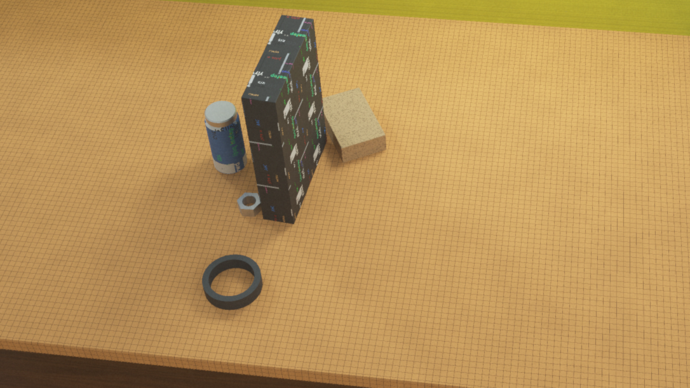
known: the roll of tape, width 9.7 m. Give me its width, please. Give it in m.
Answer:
9.7 m can't be right. It looks like about 0.1 m.
